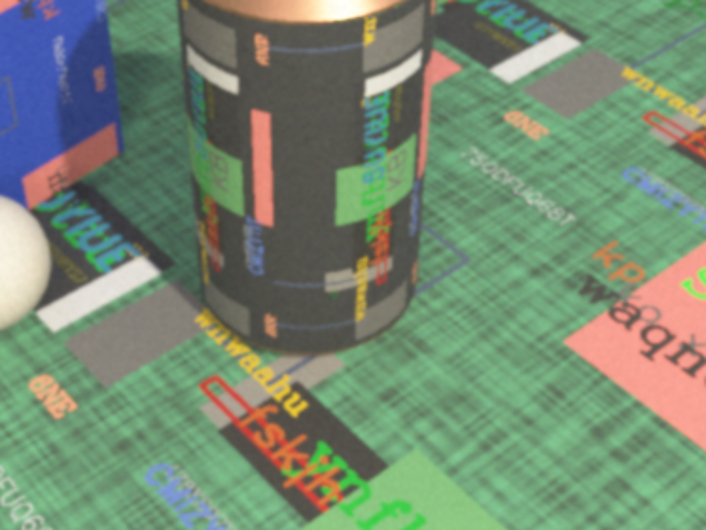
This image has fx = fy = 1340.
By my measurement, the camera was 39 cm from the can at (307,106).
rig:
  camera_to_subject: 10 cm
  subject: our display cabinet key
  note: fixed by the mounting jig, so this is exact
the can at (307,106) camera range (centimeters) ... 39
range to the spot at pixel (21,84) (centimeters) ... 48.6
